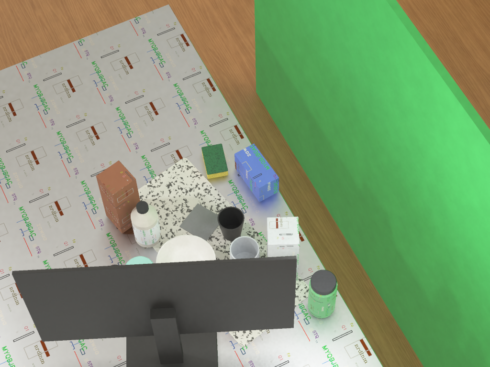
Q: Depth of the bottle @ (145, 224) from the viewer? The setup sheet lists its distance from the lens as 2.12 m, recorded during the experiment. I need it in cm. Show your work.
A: Depth ≈ 212.0 cm (your figure)
No estimate is needed, so the answer is 212.0 cm.
